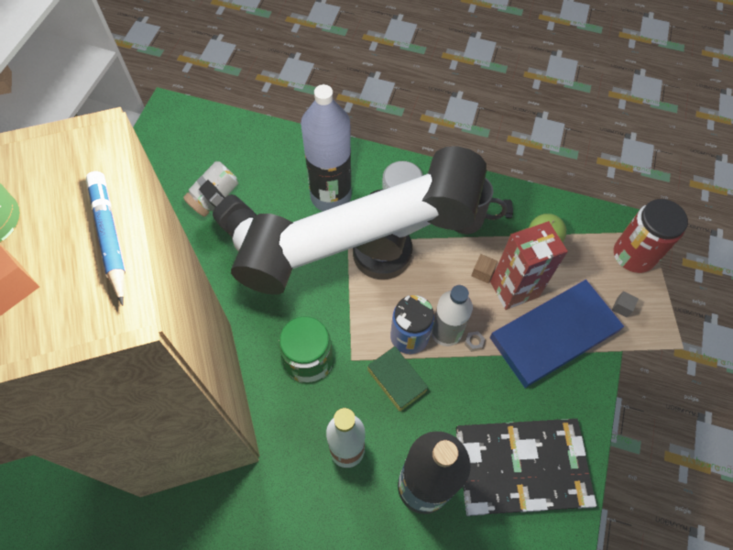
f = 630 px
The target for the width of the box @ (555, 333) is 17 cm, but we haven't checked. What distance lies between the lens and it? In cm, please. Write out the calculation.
Actual size: about 11.4 cm
Edges: (540, 305), (572, 358)
Apparent size = sqrt((572 - 540)^2 + (358 - 305)^2) = 62 px
Depth = focal length * actual size / apparent size = 630 * 11.4 / 62 = 115.8 cm
